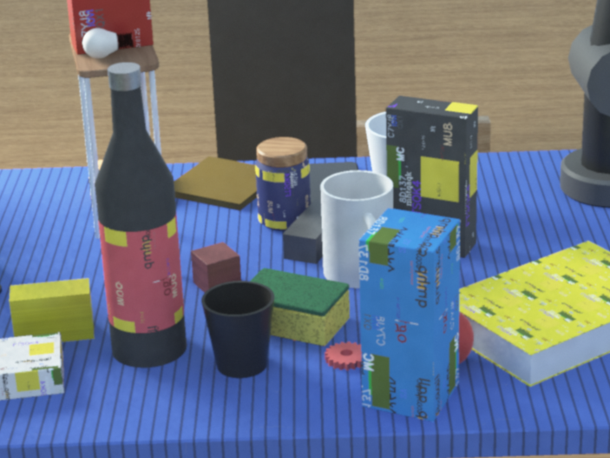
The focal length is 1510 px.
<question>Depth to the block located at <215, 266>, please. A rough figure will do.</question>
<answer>about 1.6 meters</answer>
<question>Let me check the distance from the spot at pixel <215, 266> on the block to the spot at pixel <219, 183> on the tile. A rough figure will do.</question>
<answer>about 0.3 meters</answer>
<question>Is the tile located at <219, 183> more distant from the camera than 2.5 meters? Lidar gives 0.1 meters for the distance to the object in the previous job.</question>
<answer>no</answer>
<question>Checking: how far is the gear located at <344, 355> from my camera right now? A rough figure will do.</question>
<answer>about 1.5 meters</answer>
